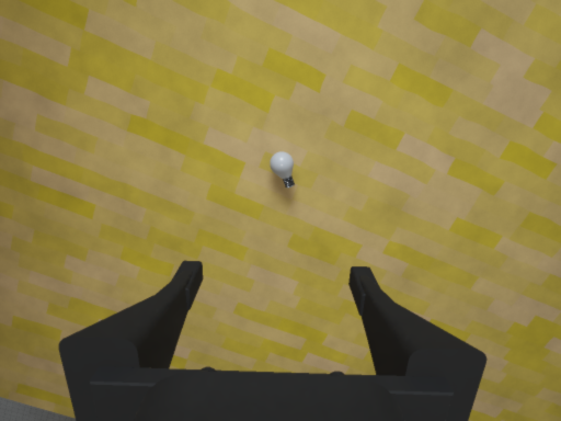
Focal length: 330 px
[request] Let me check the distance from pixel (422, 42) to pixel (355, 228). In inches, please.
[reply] roughly 8.3 inches
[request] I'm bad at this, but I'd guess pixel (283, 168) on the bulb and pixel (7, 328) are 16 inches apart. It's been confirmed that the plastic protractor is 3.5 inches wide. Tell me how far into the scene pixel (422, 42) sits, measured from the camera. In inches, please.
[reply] Looks like 13.1 inches.
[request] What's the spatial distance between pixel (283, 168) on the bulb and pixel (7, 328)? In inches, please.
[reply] Close to 17.5 inches.
